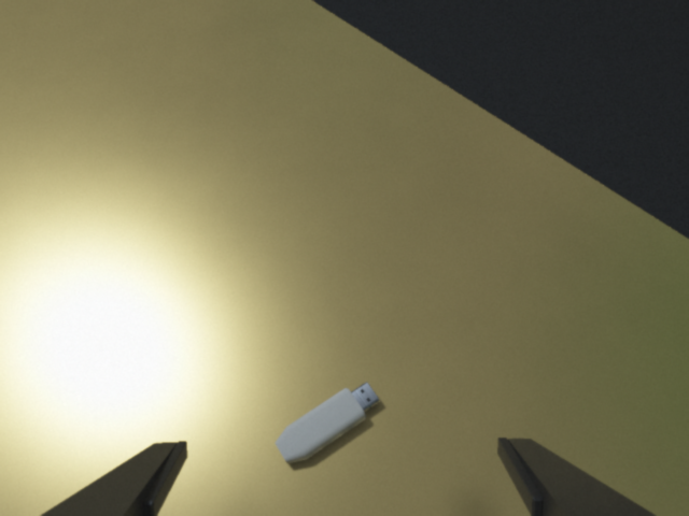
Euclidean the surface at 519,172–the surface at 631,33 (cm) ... 166.2
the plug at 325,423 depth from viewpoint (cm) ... 19.7
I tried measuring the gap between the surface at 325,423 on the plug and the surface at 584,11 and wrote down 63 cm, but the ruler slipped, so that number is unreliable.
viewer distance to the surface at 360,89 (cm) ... 28.3
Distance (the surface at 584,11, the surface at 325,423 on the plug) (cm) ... 181.2
